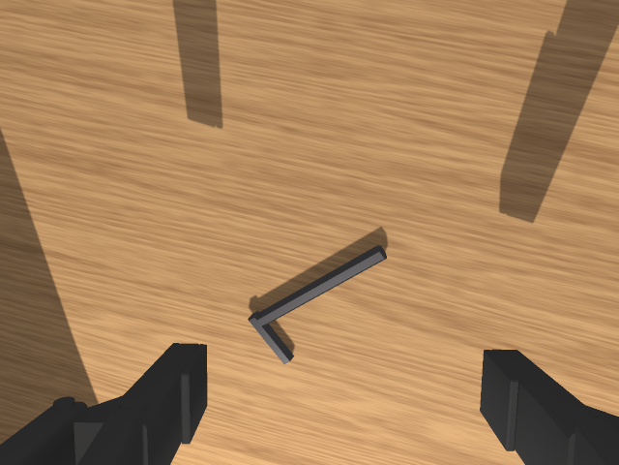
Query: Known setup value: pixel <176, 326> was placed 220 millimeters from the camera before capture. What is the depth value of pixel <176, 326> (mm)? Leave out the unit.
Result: 220
